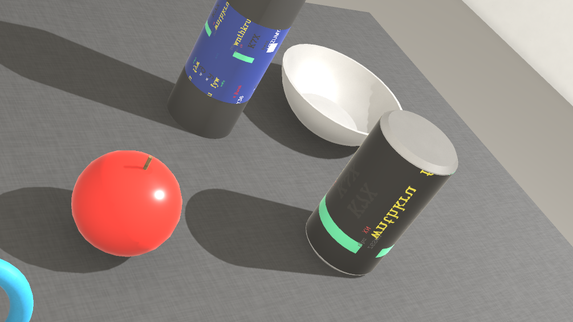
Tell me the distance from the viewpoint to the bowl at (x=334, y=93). 752 millimeters.
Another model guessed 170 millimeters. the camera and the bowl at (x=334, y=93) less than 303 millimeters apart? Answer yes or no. No.
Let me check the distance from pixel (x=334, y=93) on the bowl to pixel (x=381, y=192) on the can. 252 millimeters.
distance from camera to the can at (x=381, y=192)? 517 millimeters.
